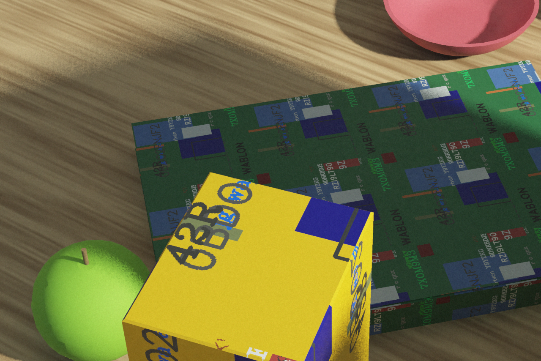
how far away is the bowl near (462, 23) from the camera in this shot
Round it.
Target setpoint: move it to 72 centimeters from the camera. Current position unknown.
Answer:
Estimated at 82 centimeters.
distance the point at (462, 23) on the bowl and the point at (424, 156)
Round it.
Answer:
Around 15 centimeters.
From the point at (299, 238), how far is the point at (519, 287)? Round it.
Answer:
approx 26 centimeters
